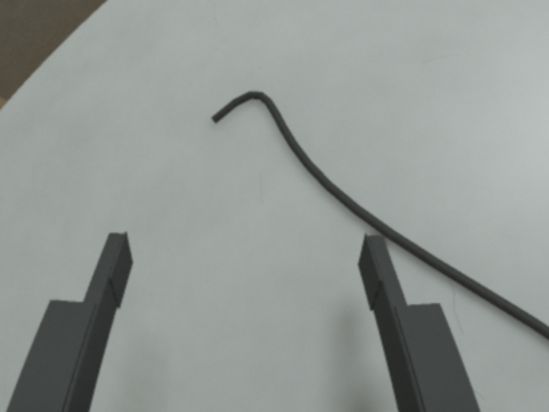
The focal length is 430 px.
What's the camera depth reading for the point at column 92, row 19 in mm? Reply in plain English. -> The point at column 92, row 19 is at a depth of 380 mm.
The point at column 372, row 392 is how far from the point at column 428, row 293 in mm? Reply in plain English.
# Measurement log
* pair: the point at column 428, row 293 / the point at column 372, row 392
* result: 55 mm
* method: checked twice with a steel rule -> Between the point at column 428, row 293 and the point at column 372, row 392, the distance is 55 mm.
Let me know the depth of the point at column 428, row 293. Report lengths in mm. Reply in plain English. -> The depth at the point at column 428, row 293 is 195 mm.
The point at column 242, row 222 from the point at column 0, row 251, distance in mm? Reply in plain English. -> The straight-line distance between the point at column 242, row 222 and the point at column 0, row 251 is 245 mm.
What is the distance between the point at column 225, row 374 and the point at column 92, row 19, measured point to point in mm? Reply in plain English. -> A string stretched from the point at column 225, row 374 to the point at column 92, row 19 would measure 365 mm.
